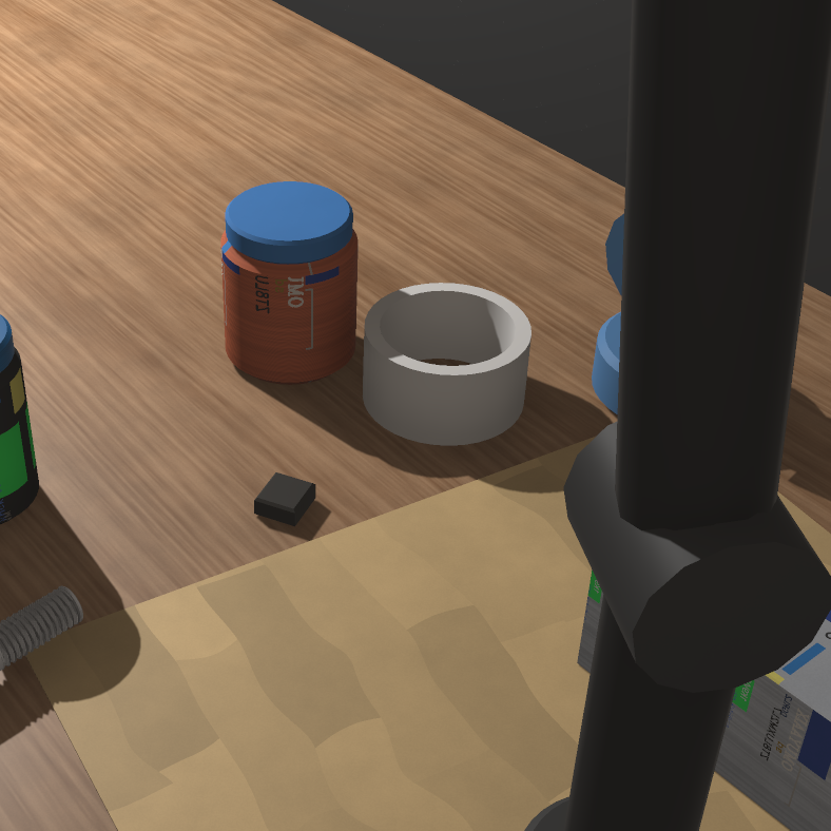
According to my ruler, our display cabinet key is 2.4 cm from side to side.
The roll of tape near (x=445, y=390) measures 8.9 cm across.
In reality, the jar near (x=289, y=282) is 7.6 cm wide.
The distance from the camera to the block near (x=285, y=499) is 74.9 cm.
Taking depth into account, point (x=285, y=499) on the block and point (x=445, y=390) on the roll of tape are 10.8 cm apart.
